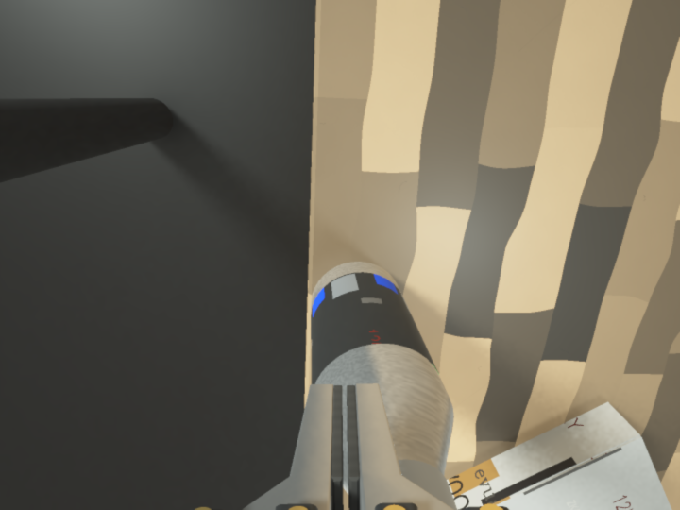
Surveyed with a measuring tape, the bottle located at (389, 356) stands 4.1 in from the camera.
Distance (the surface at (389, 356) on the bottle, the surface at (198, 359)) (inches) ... 32.7
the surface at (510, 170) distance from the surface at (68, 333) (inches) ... 35.8
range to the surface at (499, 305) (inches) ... 6.9
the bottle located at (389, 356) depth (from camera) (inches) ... 4.1
